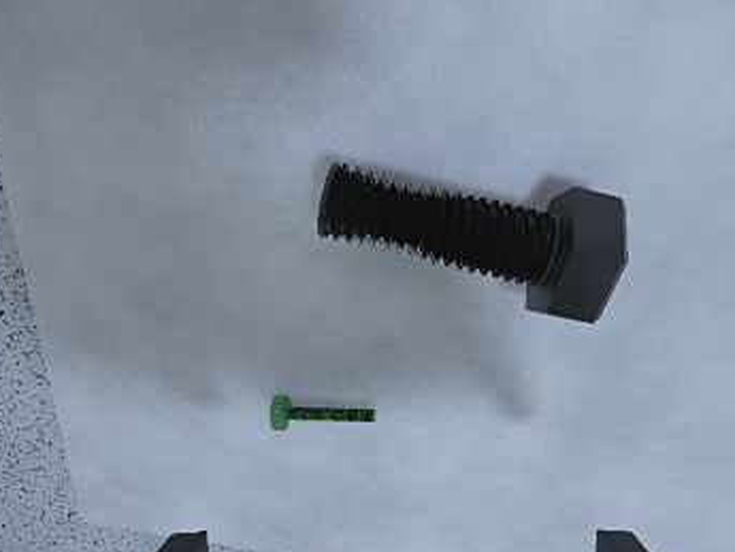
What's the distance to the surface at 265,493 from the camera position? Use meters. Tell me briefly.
Roughly 0.214 meters.
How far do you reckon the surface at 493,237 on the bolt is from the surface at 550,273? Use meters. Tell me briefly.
~0.017 meters
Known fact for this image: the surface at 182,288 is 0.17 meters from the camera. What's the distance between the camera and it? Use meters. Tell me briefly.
0.17 meters, going by the figure you gave.
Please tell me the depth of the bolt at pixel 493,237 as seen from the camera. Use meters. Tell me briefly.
Depth: 0.123 meters.
